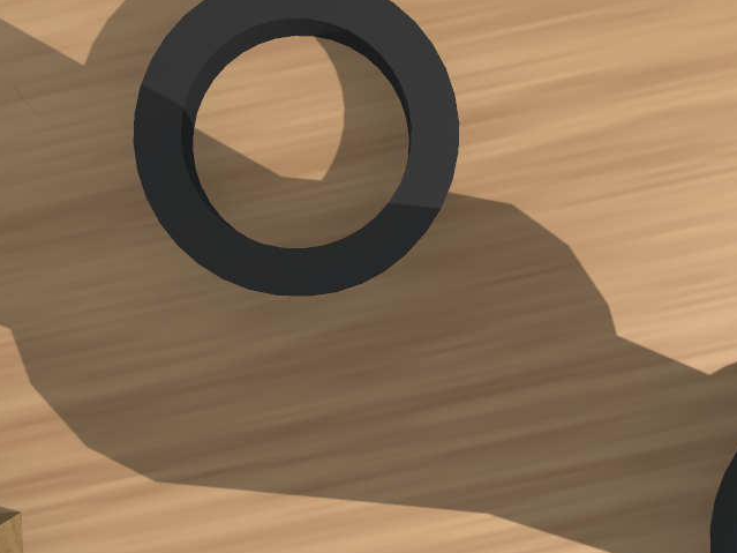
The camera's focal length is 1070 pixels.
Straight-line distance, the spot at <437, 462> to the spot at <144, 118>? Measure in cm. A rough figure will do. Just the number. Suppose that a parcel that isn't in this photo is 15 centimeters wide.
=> 15
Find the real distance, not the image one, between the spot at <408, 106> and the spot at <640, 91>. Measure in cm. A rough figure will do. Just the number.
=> 9
